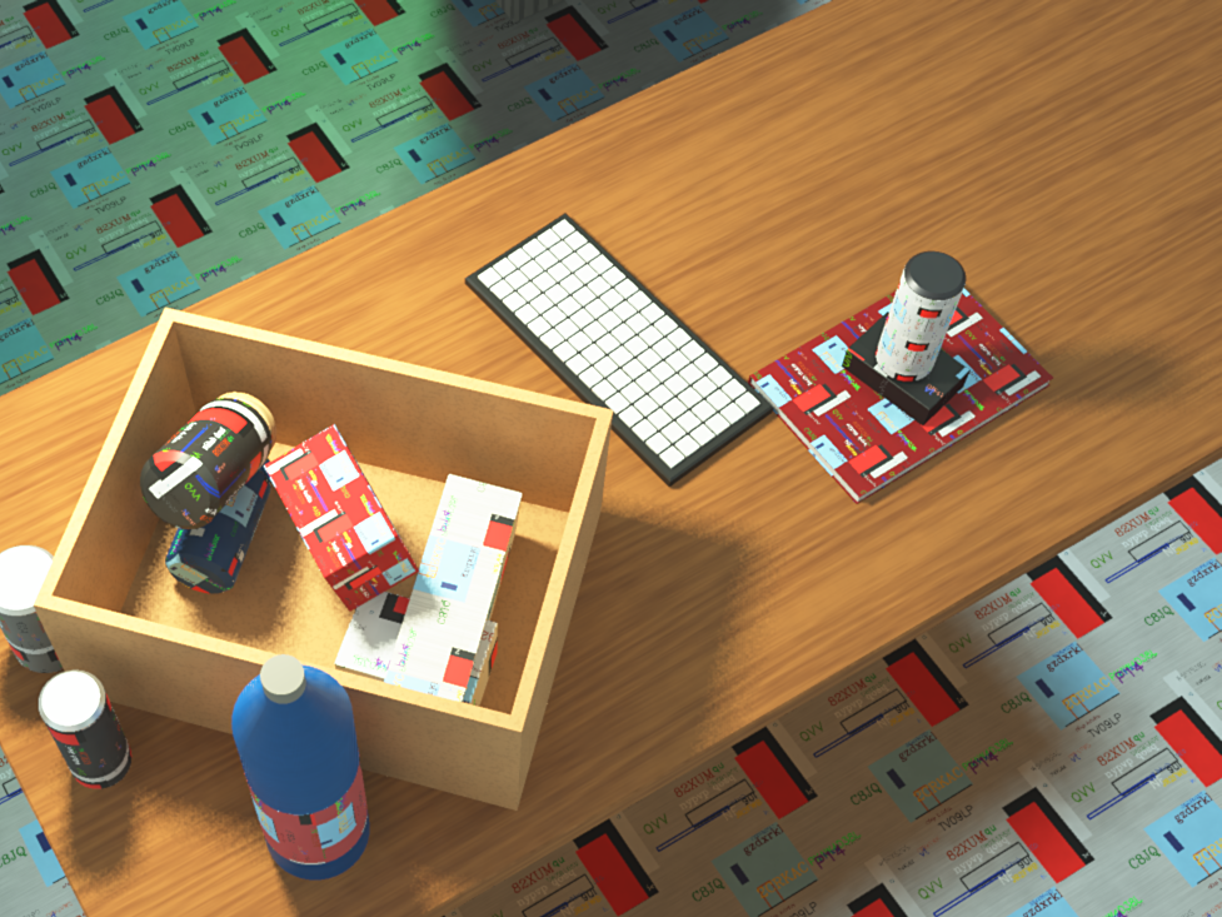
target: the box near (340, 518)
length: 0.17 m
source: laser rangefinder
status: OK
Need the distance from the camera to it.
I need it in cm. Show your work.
Physical size ≈ 17.0 cm (given)
Endpoints: (298, 445), (381, 592)
Size in the image = √((381 - 298)² + (592 - 445)²) = 169 px
Focal length ≈ 1780 px
Depth = focal length × physical size / size in the image = 1780 × 17.0 / 169 = 179.1 cm
